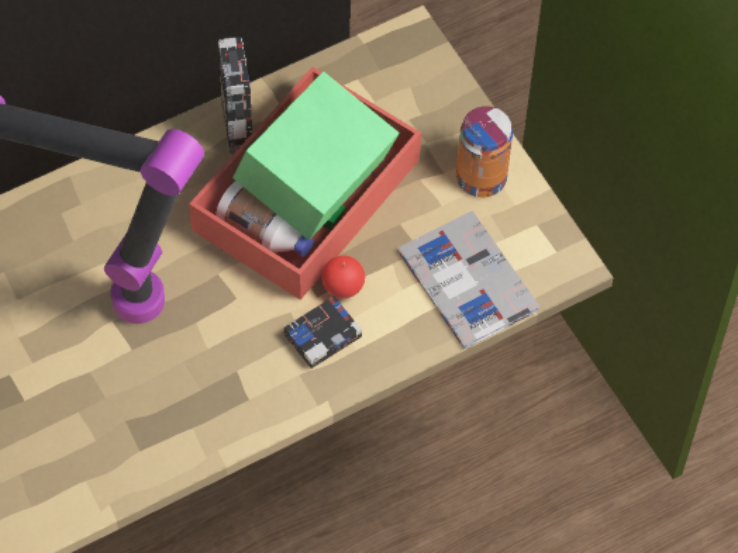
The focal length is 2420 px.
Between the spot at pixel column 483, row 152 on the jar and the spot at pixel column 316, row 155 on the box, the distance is 0.8 feet.
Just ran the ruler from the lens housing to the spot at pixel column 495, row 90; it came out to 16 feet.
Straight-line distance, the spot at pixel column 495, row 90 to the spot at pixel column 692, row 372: 3.2 feet.
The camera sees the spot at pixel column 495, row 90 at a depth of 16 feet.
